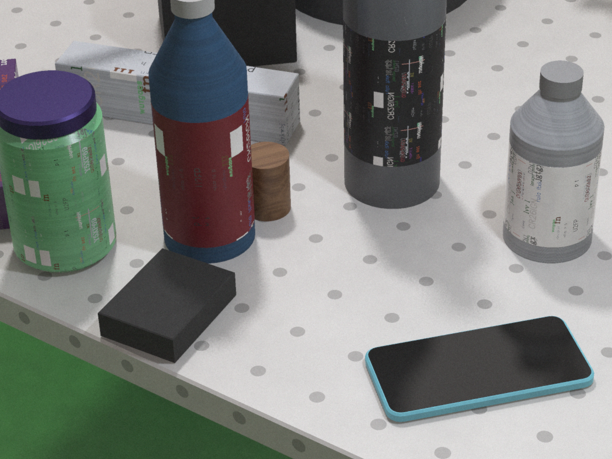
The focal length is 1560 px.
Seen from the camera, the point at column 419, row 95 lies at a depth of 1156 mm.
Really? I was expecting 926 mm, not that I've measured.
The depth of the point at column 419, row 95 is 1156 mm.
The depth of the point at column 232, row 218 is 1147 mm.
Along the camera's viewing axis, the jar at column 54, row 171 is 1097 mm out.
